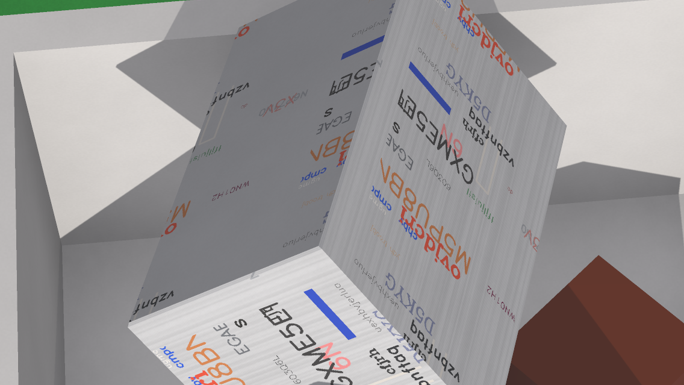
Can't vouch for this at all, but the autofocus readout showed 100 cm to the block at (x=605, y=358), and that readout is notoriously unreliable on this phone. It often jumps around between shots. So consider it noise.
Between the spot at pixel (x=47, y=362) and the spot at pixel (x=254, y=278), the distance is 15.6 cm.
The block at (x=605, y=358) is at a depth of 87.6 cm.
